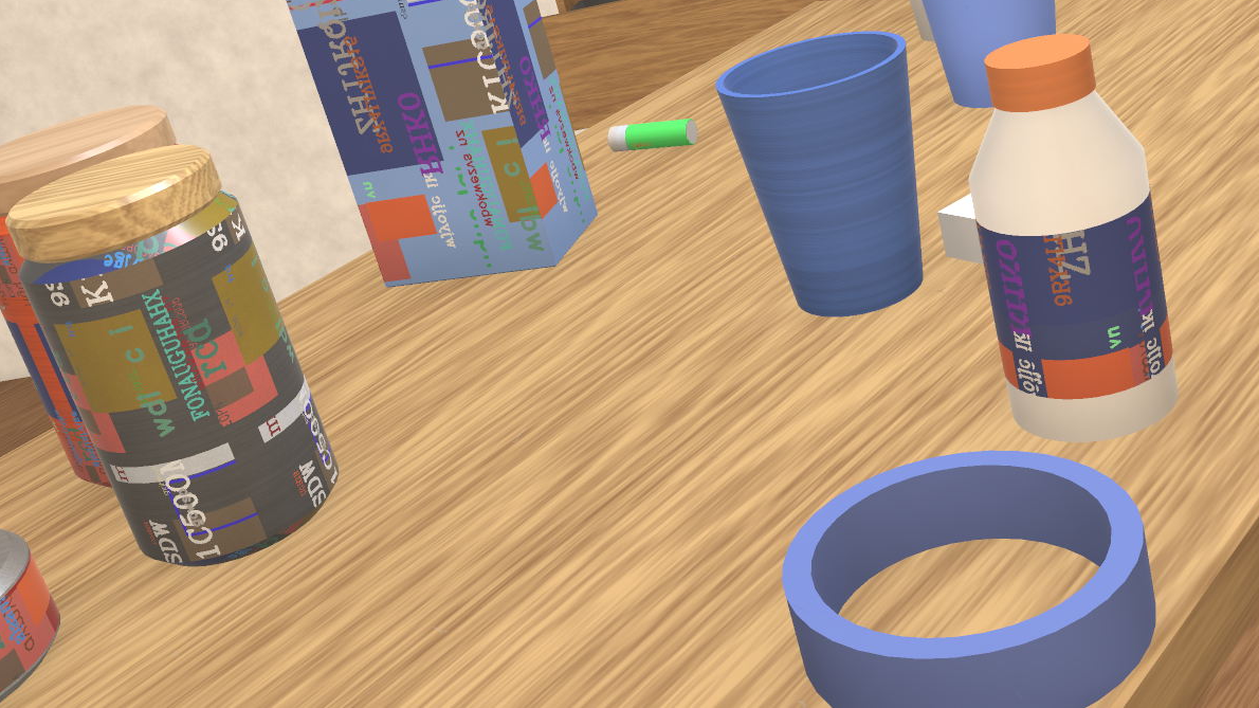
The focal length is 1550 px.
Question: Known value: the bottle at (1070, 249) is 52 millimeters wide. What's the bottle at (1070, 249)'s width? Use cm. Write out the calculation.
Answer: Actual span = 5.2 cm (given)
Answer: 5.2 cm
